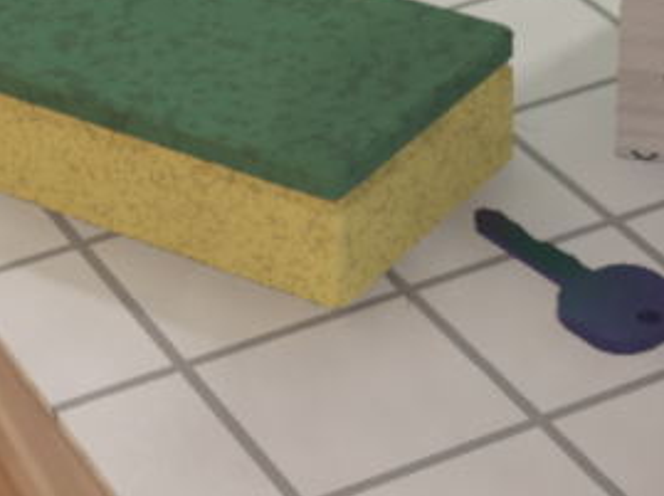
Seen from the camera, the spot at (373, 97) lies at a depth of 38 centimetres.
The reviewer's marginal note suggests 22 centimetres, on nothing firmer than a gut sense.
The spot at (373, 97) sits 38 centimetres from the camera.
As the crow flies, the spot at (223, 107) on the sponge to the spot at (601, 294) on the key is 7 centimetres.
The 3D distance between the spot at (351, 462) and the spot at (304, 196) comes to 5 centimetres.
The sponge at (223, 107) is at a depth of 38 centimetres.
